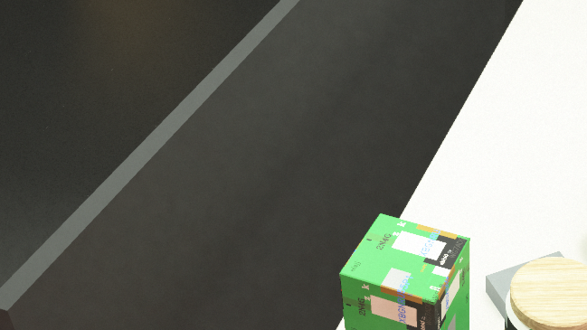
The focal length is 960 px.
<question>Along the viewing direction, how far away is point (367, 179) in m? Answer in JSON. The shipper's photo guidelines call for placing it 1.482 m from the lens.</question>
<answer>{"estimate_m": 1.341}</answer>
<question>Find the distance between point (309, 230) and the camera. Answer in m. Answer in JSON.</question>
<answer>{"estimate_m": 1.187}</answer>
